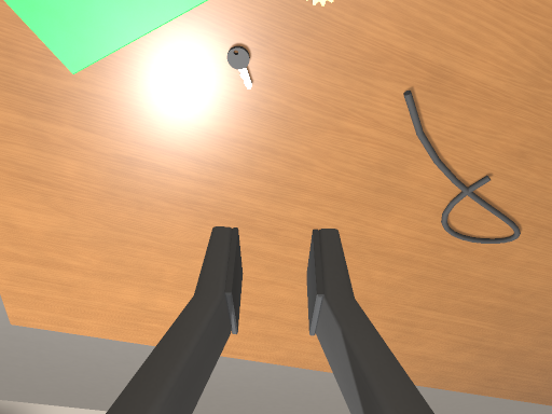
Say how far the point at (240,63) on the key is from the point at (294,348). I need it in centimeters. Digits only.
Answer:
60.1
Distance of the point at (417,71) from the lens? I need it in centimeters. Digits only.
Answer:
31.4
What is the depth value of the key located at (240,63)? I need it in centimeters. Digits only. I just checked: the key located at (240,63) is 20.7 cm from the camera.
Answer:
20.7
